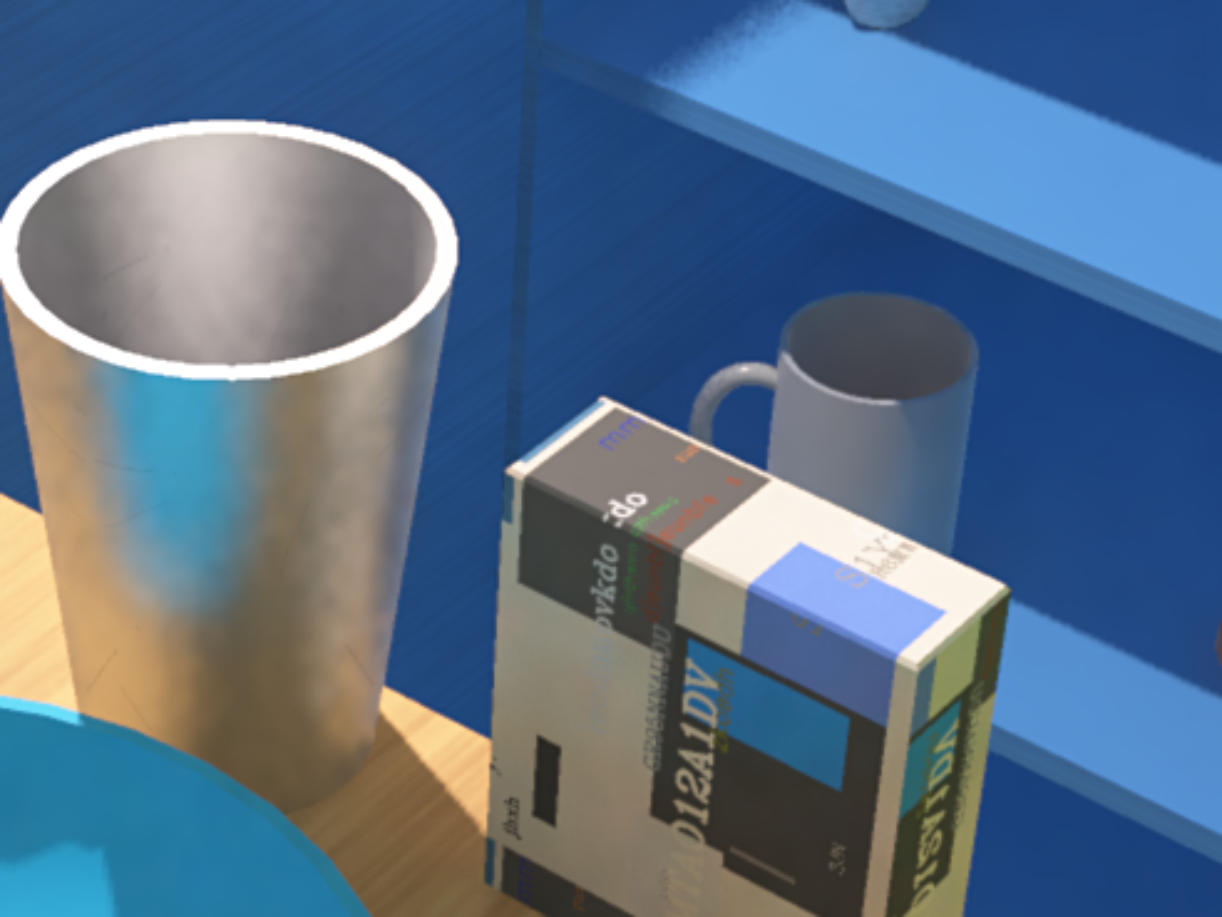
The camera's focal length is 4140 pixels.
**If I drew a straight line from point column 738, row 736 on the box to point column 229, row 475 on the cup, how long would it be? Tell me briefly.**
~3.6 inches

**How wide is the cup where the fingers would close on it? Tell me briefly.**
Somewhere near 2.6 inches.

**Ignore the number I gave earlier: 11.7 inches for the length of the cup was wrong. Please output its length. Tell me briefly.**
Roughly 4.1 inches at its longest.

